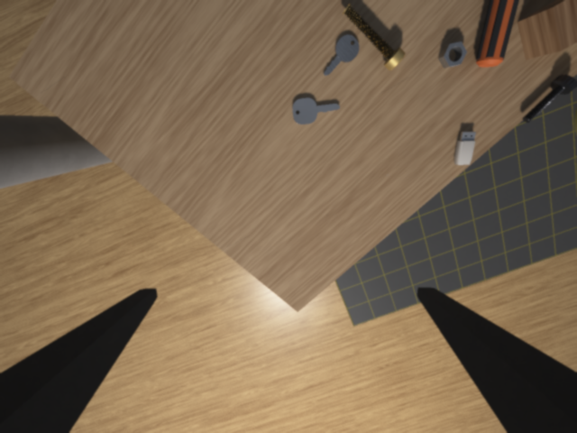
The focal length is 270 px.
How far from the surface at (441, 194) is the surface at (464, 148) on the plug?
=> About 55 millimetres, straight-line.
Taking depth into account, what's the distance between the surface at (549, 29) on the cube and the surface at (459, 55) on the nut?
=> About 68 millimetres apart.
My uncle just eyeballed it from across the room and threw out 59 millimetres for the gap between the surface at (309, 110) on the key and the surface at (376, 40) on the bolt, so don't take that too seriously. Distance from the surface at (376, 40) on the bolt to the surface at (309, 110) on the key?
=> Looks like 85 millimetres.
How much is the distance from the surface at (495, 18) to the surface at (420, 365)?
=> 1438 millimetres or so.
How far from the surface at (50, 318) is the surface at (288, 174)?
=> About 1383 millimetres, straight-line.
